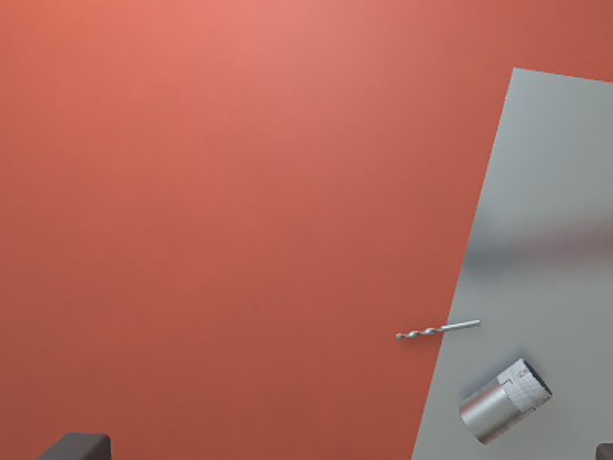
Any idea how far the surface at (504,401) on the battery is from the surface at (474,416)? about 25 mm
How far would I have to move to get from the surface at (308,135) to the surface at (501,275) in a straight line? about 196 mm
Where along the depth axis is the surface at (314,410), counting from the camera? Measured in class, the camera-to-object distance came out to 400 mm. 400 mm
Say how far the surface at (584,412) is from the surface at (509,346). about 74 mm
